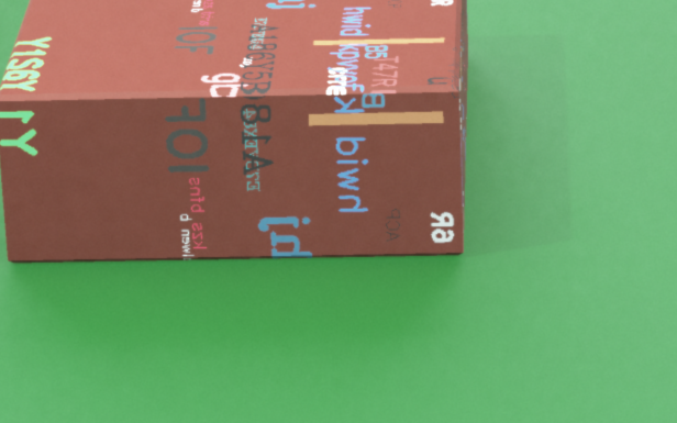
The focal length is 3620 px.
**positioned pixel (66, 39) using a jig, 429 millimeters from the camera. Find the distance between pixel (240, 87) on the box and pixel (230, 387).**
I get 40 millimeters.

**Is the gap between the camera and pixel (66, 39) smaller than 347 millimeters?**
No

